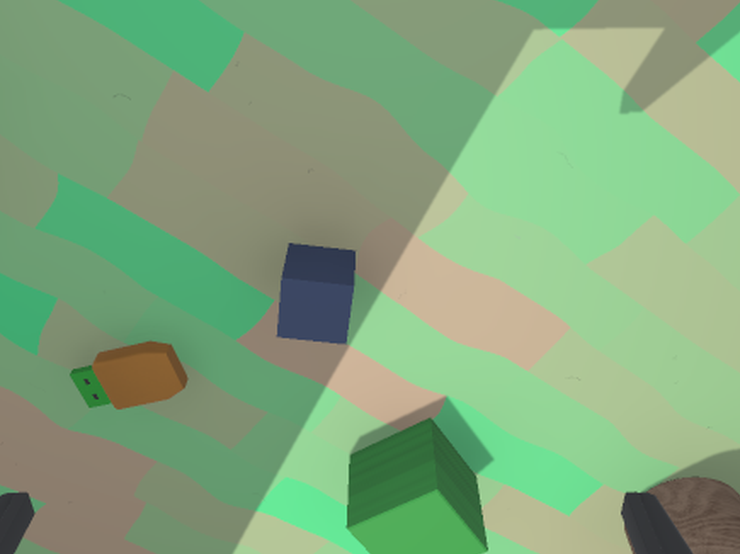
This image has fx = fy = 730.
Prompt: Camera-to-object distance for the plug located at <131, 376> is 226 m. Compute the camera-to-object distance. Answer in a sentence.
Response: I think there's been a mix-up: it looks like 226 mm, not 226 m.

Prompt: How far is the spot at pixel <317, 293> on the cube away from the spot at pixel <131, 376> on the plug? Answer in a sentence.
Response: I'd say 71 mm.

